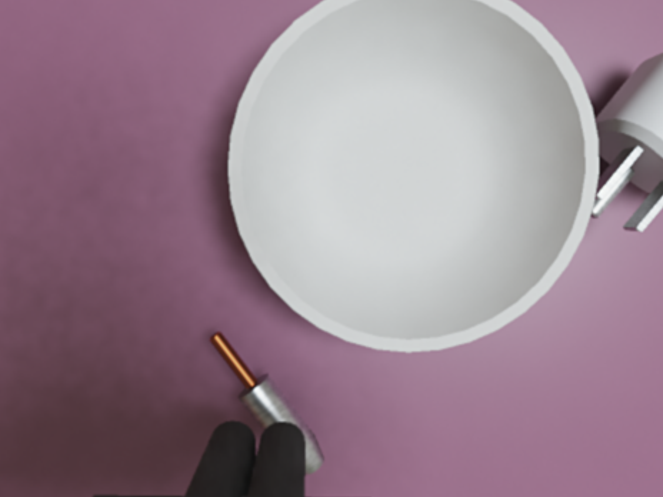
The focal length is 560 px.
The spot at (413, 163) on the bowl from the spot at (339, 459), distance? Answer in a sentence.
They're about 8.7 cm apart.
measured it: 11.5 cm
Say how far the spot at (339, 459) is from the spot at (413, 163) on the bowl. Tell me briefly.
11.5 cm
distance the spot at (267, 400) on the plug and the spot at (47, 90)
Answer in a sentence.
It comes to 13.6 cm.
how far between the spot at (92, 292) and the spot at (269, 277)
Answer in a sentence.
I get 7.6 cm.
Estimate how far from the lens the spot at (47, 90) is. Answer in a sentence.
That's 19.9 cm.
